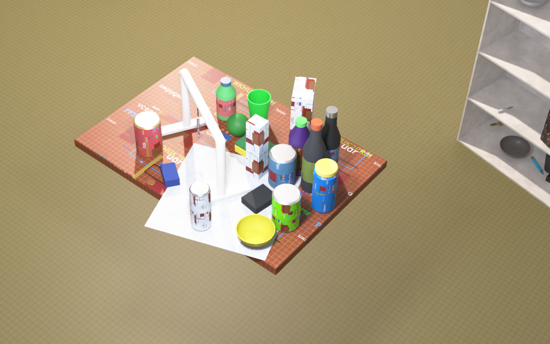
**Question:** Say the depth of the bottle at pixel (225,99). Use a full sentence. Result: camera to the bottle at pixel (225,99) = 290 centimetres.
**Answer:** The camera sees the bottle at pixel (225,99) at a depth of 290 centimetres.

